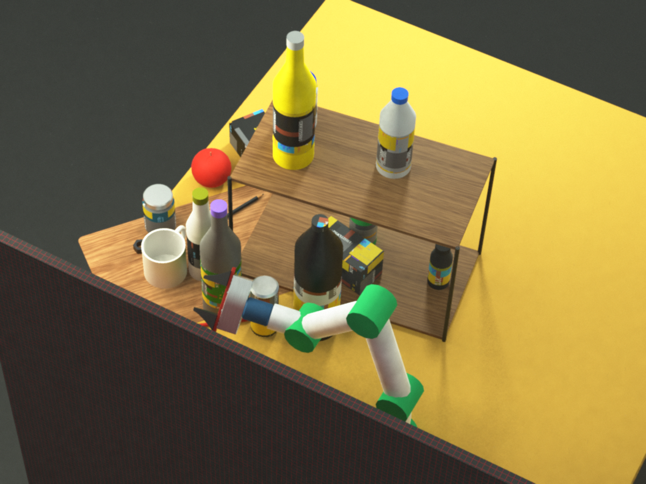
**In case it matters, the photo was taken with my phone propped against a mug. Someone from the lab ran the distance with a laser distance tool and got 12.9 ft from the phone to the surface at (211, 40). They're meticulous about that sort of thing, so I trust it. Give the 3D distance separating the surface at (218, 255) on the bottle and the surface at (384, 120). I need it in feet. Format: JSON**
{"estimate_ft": 1.1}

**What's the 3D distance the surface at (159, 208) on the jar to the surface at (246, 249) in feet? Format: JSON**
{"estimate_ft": 0.5}

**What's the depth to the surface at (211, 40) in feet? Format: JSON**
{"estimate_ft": 12.9}

